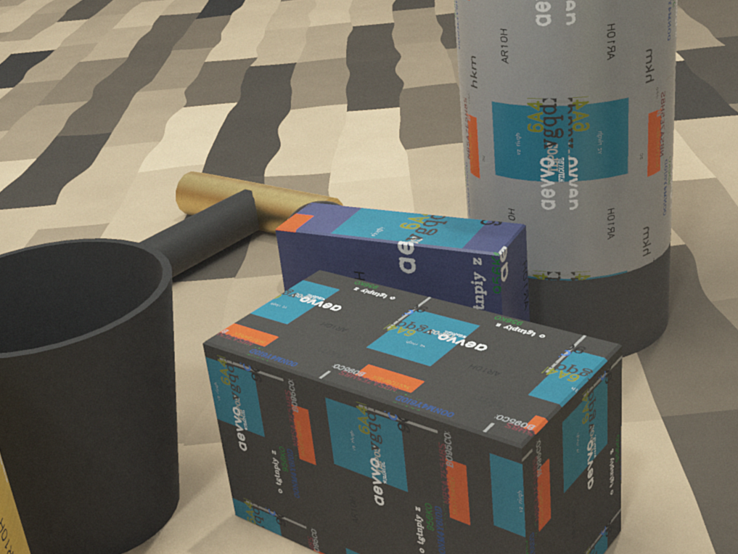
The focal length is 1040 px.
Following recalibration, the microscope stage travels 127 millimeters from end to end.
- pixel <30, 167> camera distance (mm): 762
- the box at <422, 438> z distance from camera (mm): 295
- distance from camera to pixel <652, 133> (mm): 409
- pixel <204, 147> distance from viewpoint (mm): 764
